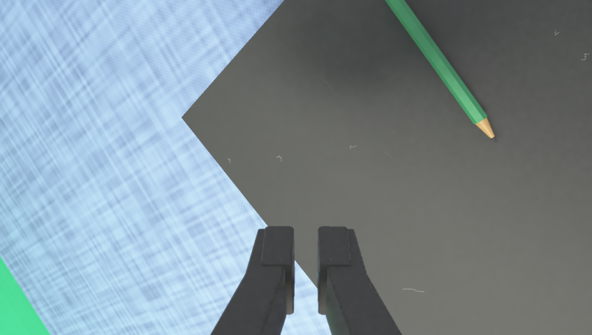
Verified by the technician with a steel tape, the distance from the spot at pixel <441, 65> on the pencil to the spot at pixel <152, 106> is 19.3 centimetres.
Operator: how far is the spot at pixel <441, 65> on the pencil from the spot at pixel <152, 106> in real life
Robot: It's 19.3 centimetres, as stated.
